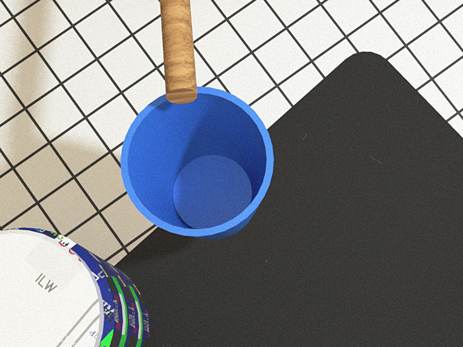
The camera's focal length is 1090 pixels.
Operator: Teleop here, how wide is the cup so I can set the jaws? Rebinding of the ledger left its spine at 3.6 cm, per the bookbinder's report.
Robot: 6.5 cm.
